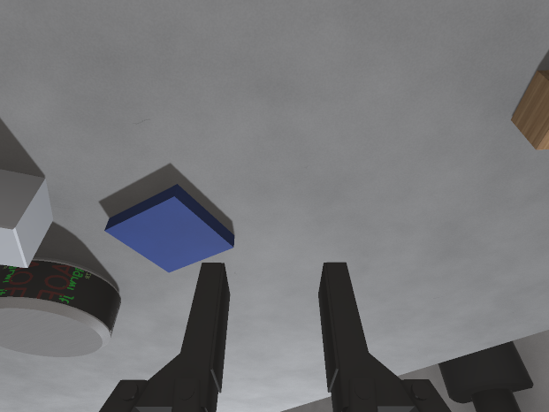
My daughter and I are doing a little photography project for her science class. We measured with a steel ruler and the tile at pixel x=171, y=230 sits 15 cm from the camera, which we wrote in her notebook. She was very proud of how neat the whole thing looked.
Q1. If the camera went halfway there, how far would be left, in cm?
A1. 7.5

